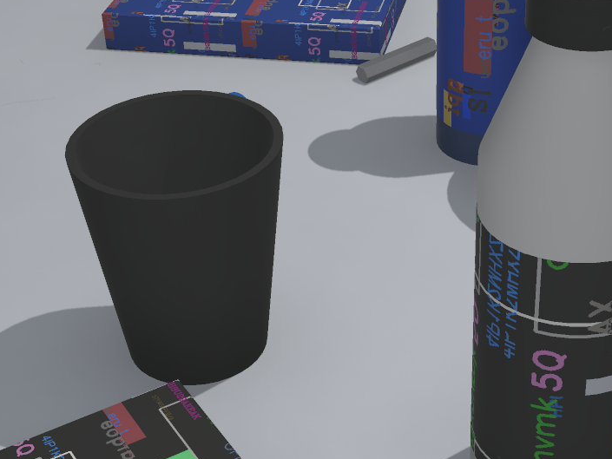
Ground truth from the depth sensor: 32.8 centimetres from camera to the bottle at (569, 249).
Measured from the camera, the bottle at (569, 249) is 32.8 centimetres away.
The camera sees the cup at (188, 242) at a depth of 40.7 centimetres.
